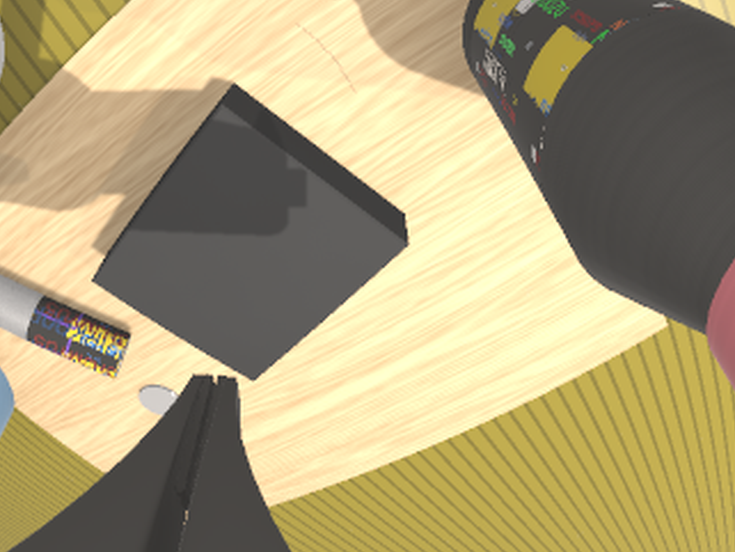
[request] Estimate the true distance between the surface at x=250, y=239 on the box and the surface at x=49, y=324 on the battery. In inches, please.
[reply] 4
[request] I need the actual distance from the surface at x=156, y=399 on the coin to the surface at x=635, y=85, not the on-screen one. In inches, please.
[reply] 9.7
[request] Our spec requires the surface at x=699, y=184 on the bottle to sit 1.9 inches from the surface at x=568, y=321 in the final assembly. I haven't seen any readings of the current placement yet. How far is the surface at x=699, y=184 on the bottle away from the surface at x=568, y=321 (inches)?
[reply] 7
